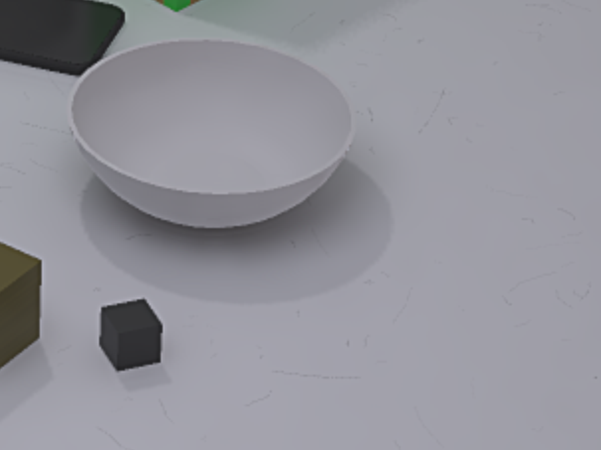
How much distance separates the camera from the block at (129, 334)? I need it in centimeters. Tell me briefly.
The block at (129, 334) is at a depth of 187 cm.
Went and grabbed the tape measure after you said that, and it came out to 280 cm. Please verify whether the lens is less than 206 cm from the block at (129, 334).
no
